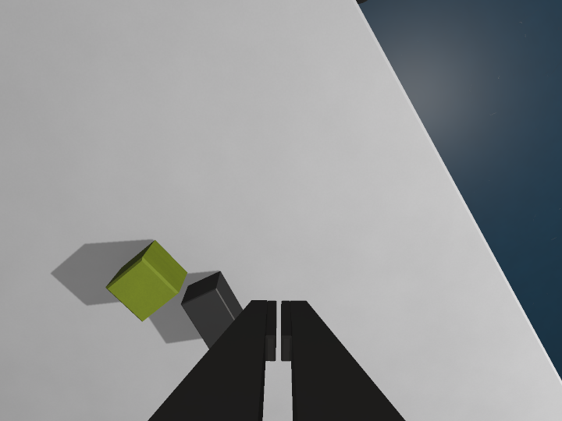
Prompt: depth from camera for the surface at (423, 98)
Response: ~88.6 centimeters.

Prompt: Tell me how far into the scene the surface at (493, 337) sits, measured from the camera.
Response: ~24.1 centimeters.

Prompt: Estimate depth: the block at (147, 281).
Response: ~19.3 centimeters.

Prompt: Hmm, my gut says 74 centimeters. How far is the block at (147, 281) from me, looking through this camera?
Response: ~19.3 centimeters.

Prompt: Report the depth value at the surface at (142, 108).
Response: ~19.4 centimeters.

